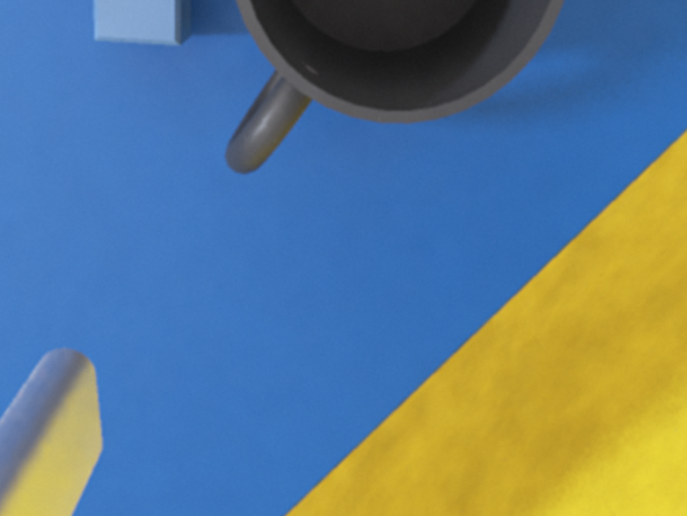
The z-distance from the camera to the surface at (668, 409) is 0.575 metres.
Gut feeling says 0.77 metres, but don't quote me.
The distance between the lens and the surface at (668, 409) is 0.575 metres.
